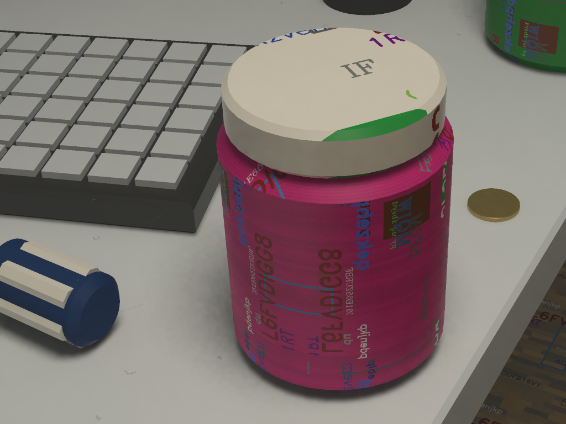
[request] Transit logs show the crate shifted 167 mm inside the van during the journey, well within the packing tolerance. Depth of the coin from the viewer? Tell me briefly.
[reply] Depth: 412 mm.
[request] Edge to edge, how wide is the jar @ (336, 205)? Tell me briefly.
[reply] I'd say 67 mm.
